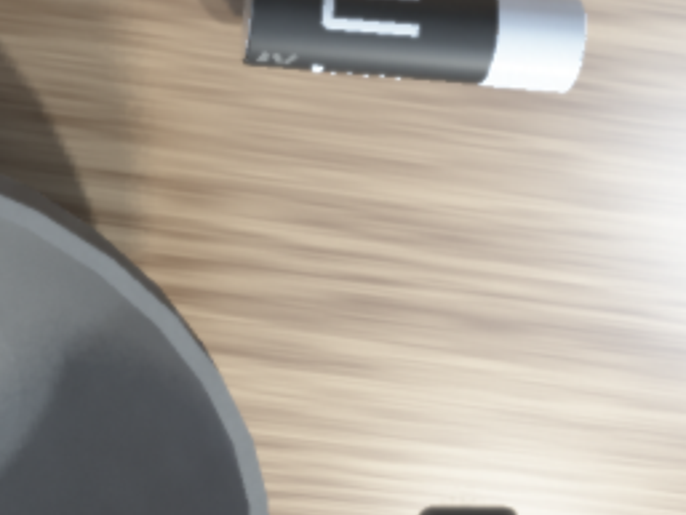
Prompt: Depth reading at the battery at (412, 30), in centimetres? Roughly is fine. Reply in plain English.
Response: Around 22 cm.

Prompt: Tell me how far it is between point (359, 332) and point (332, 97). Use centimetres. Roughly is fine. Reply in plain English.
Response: Somewhere around 5 cm.

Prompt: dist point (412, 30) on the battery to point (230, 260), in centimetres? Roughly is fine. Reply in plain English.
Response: It comes to 6 cm.

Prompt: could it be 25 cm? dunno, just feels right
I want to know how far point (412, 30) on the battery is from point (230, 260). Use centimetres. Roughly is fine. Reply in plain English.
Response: ~6 cm

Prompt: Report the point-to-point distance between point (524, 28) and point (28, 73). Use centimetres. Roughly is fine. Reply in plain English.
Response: Around 8 cm.

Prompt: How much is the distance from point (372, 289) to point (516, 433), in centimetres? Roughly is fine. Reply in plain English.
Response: It's about 4 cm.

